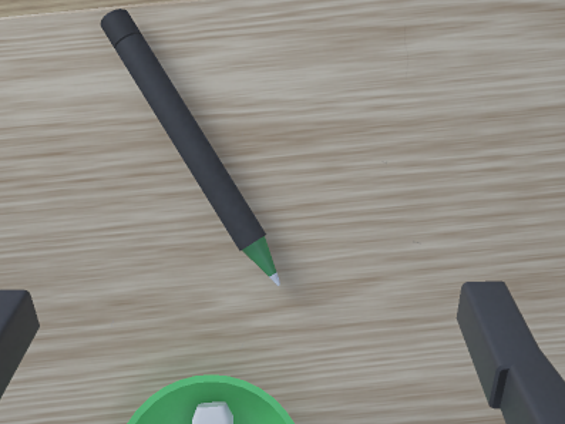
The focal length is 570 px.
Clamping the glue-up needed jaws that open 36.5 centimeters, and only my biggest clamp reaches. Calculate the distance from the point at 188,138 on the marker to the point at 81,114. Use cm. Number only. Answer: 5.7
